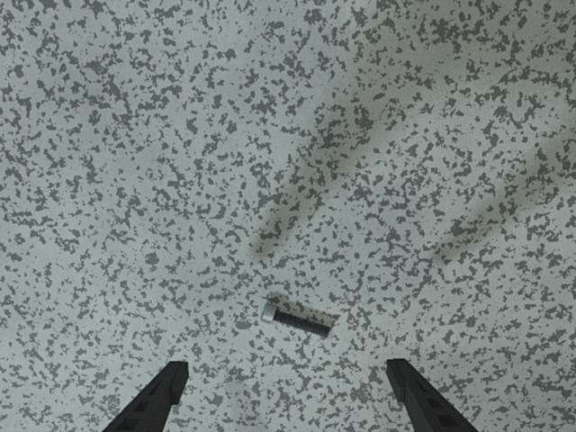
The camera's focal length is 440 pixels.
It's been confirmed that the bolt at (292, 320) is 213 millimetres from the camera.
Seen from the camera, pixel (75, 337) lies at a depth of 225 millimetres.
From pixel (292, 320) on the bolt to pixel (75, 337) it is 113 millimetres.
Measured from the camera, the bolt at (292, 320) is 213 millimetres away.
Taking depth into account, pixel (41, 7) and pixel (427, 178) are 190 millimetres apart.
